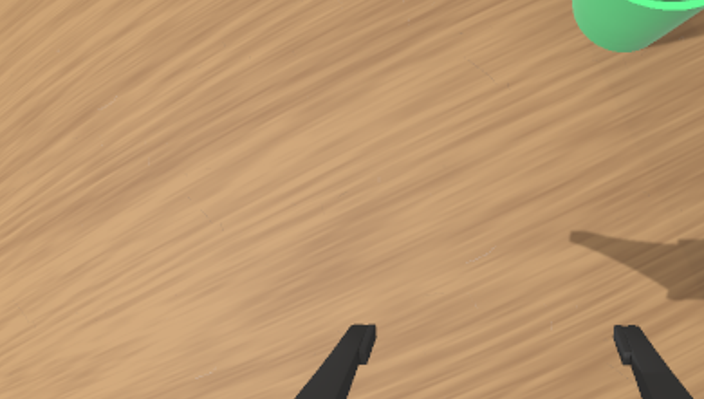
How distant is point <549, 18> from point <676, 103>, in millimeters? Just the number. 79
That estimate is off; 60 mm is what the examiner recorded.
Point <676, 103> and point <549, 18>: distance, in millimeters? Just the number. 60
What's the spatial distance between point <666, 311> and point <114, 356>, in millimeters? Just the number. 248
